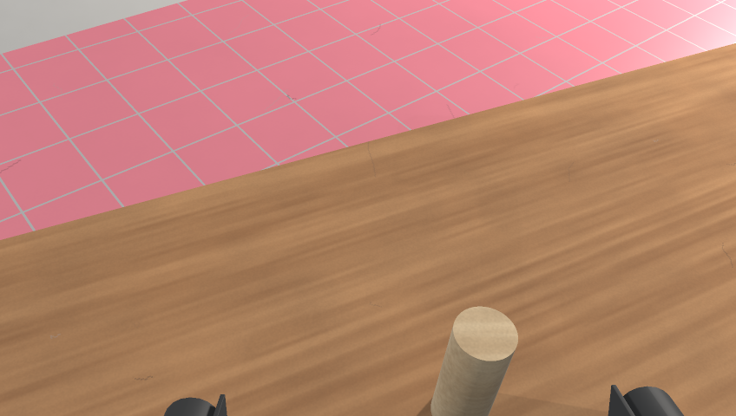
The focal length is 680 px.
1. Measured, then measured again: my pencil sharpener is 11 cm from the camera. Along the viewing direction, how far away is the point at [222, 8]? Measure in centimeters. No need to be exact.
That's 38 cm.
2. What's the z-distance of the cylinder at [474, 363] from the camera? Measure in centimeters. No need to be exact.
18 cm from the camera.
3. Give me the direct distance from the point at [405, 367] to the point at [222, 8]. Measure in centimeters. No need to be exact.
Close to 24 cm.
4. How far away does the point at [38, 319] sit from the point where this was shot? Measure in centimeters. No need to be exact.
It's roughly 23 cm from the lens.
